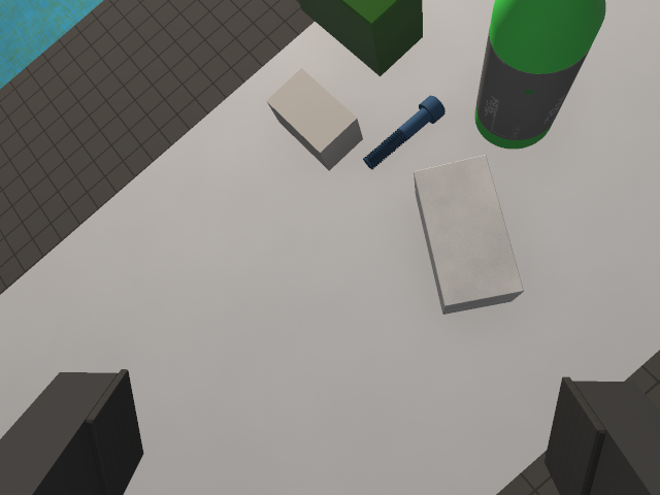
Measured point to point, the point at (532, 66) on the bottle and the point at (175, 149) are 29.1 centimeters apart.
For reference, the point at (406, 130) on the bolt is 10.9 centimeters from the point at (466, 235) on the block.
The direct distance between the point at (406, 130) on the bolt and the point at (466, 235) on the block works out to 10.9 centimeters.
